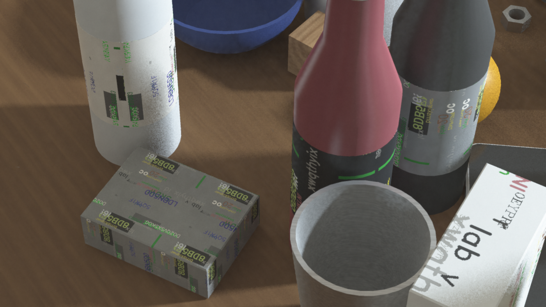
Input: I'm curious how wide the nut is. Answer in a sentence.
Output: The true width of the nut is 2.2 centimetres.
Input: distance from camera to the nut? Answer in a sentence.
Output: The distance between the lens and the nut is 88.3 centimetres.
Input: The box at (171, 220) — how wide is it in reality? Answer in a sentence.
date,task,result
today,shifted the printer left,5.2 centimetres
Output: For the box at (171, 220), the width is 9.5 centimetres.
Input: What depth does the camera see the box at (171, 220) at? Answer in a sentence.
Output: The camera depth at the box at (171, 220) is 71.2 centimetres.
